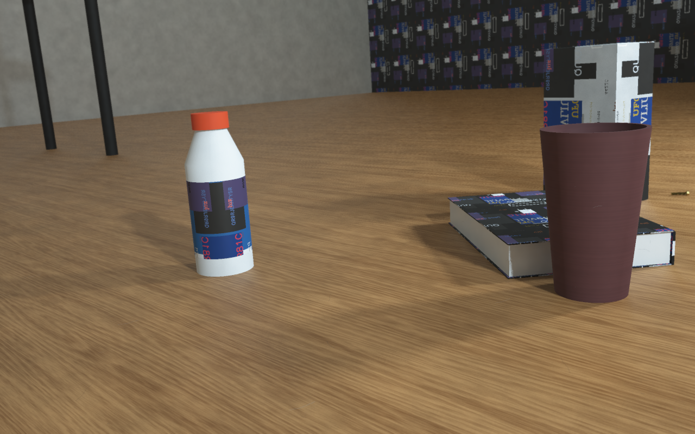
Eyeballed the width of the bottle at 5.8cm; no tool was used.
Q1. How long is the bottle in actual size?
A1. 13.4cm

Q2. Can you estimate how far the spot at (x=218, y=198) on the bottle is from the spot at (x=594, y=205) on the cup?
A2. 28.4cm

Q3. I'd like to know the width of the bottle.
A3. 4.7cm

